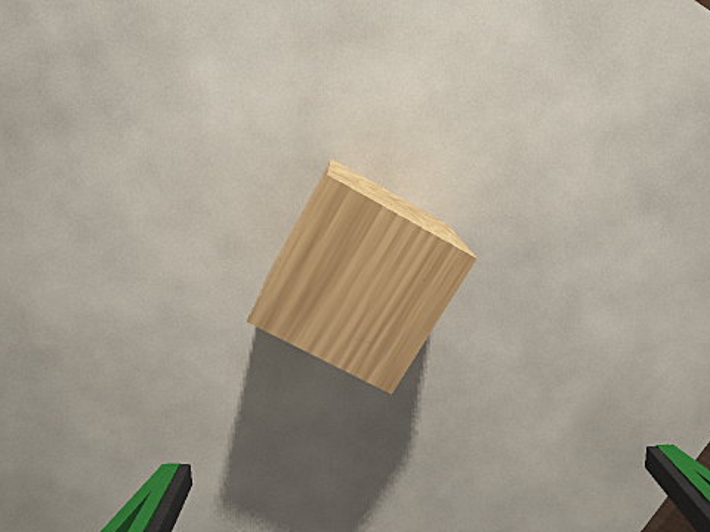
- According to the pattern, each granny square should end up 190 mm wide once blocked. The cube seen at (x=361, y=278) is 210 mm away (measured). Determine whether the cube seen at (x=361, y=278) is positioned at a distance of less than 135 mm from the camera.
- no
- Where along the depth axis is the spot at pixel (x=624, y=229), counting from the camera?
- about 268 mm
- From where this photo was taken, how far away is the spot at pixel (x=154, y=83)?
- about 249 mm
